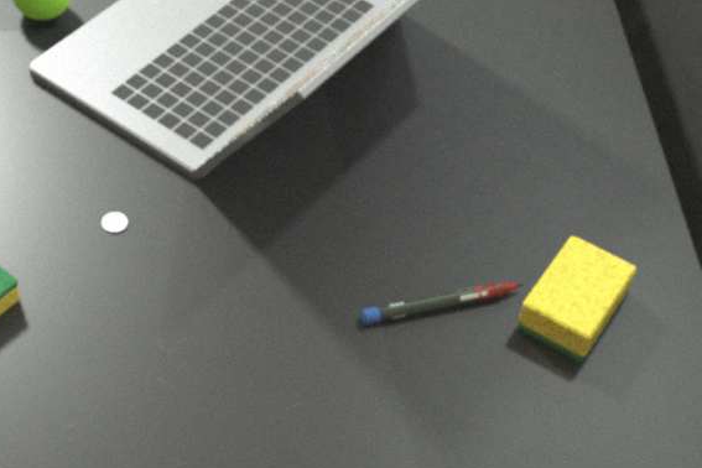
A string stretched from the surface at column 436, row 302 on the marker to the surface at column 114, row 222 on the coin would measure 280 millimeters.
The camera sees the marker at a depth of 1174 millimeters.
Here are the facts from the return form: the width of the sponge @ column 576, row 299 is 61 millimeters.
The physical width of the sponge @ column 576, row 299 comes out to 61 millimeters.
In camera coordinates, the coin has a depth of 1247 millimeters.
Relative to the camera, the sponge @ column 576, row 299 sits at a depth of 1162 millimeters.
